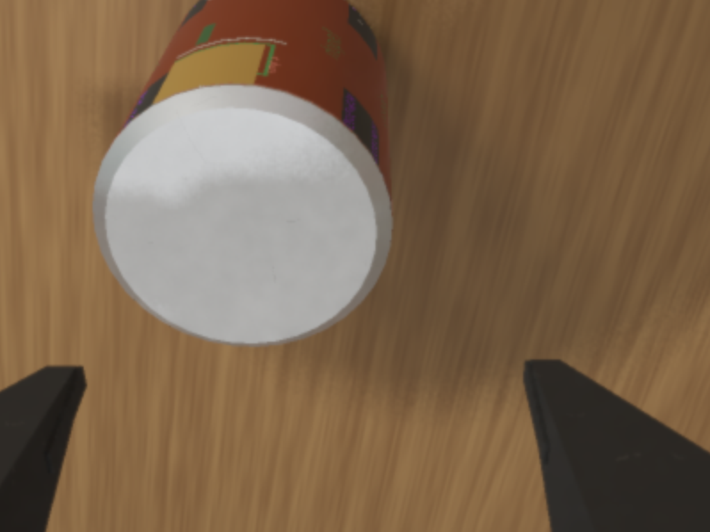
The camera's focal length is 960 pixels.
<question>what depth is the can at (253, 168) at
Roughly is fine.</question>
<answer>0.23 m</answer>
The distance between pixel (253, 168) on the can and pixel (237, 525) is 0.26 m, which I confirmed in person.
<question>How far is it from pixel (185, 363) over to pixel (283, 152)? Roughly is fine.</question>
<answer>0.19 m</answer>
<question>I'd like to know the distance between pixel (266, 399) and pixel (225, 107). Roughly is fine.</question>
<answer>0.21 m</answer>
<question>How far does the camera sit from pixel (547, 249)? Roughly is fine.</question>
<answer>0.37 m</answer>
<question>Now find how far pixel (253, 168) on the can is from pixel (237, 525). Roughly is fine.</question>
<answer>0.26 m</answer>
